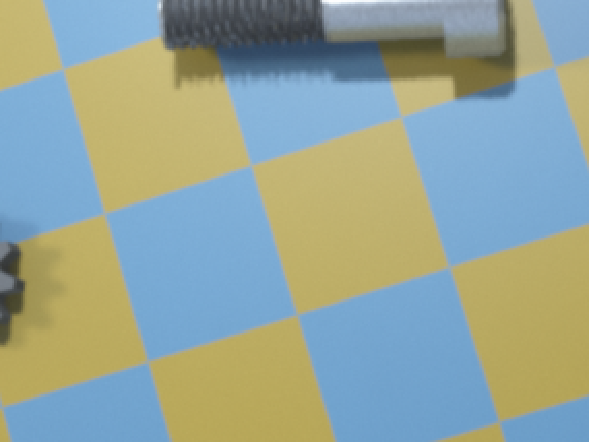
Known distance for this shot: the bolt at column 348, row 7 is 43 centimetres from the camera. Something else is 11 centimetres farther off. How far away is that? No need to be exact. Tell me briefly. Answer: That comes to 54 centimetres.
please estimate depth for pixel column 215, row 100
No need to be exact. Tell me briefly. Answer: The camera is 46 centimetres from pixel column 215, row 100.
